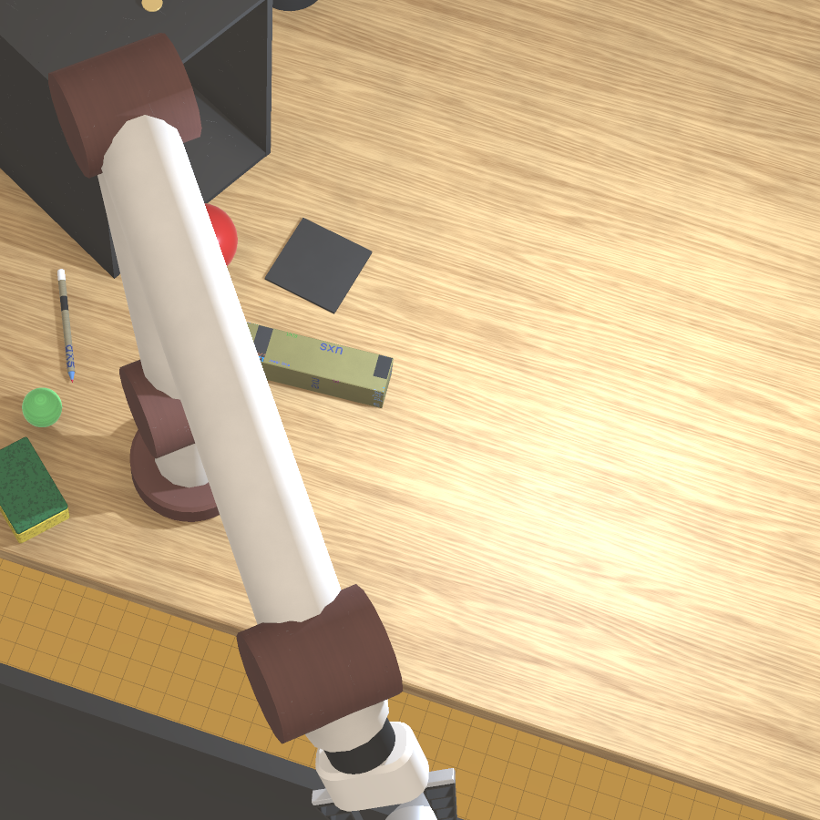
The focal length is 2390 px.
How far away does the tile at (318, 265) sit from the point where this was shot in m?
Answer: 2.69 m.
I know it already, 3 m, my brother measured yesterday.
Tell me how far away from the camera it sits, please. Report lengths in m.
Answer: 3 m.
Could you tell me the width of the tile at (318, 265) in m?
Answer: 0.1 m.
